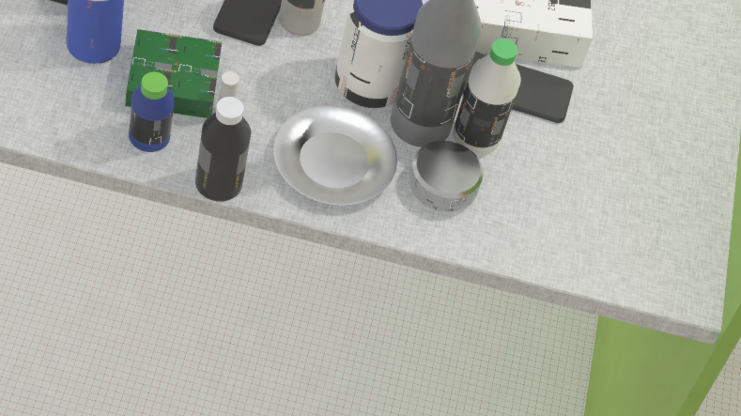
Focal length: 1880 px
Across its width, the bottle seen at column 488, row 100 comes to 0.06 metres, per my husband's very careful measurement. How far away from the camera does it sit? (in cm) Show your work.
Actual size = 6.0 cm (as stated)
Opposite edges: (466, 88), (512, 104)
Size in pixels = √((512 − 466)² + (104 − 88)²) = 49 px
Depth = focal length × actual size ÷ size in pixels = 1880 × 6.0 ÷ 49 = 230.2 cm
